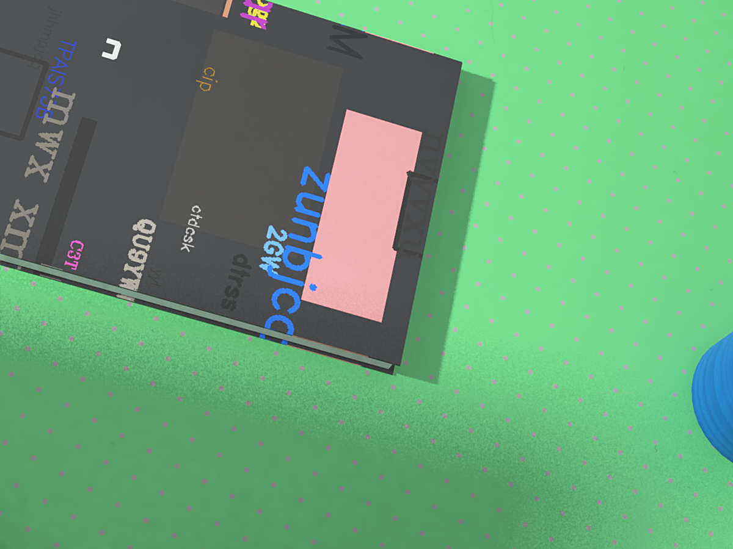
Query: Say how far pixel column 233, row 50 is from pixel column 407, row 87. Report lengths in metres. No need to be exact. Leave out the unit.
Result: 0.07
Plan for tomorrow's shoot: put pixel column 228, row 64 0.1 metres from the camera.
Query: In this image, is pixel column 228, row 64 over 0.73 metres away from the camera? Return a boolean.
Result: False
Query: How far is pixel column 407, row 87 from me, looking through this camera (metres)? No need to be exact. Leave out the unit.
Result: 0.57
